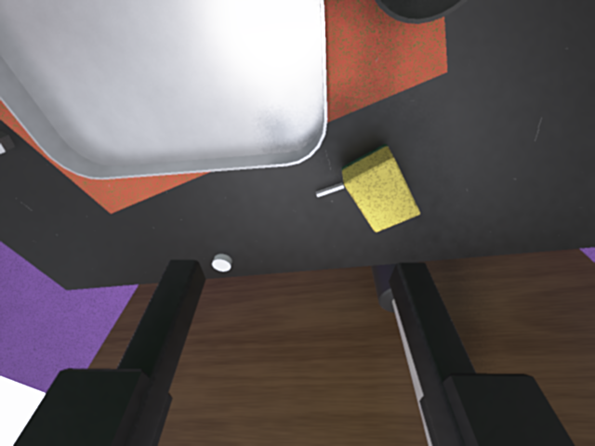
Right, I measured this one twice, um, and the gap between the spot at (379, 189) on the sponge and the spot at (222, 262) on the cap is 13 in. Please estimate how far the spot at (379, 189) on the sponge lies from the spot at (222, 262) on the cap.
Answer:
According to the information above, 13 in.
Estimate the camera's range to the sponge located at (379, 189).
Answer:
Depth: 13.3 in.
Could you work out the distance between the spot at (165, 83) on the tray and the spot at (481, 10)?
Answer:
Straight line: 13.6 in.
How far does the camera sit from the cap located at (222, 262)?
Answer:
Depth: 19.8 in.
